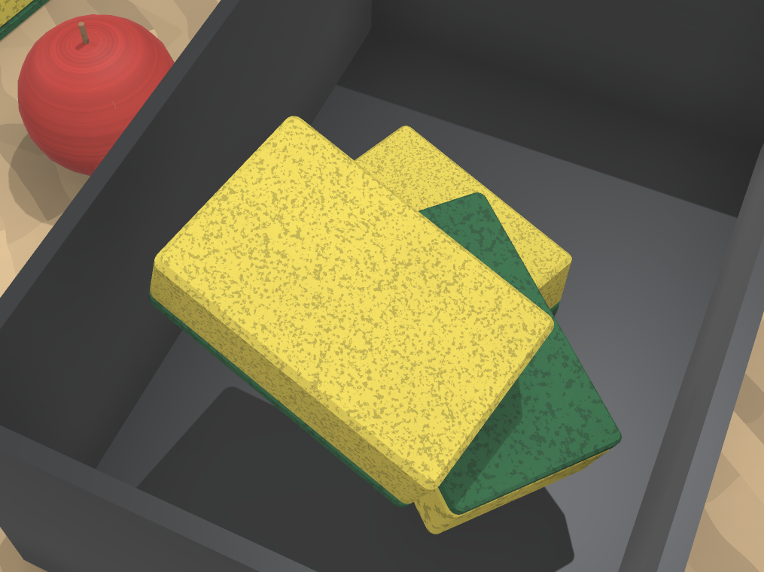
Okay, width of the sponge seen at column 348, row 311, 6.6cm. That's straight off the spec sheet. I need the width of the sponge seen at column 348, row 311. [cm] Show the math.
True size = 6.6 cm, as given
So the width is 6.6 cm.
